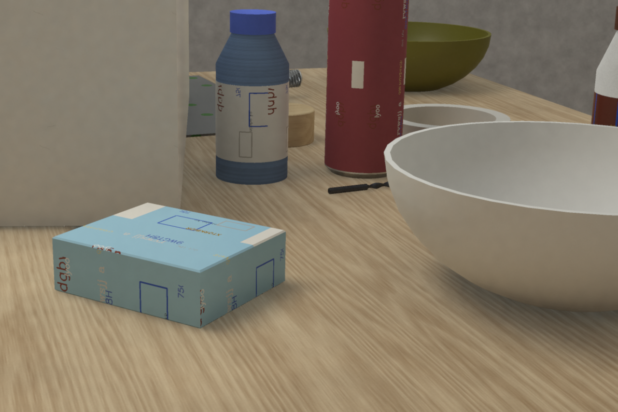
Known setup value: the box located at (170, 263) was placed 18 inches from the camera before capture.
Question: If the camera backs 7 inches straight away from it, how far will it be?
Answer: 25 inches

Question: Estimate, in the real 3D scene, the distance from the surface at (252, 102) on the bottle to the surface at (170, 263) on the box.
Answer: 9.1 inches

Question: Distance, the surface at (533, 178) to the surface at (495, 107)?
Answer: 14.8 inches

